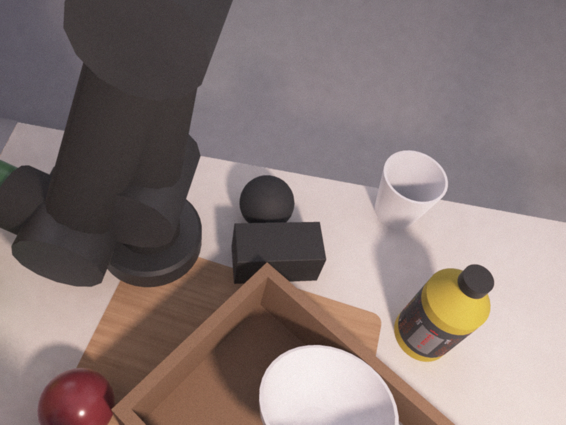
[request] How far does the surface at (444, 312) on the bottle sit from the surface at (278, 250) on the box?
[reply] I get 18.4cm.
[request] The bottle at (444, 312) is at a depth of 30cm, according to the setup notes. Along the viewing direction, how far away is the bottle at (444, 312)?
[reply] Depth: 30cm.
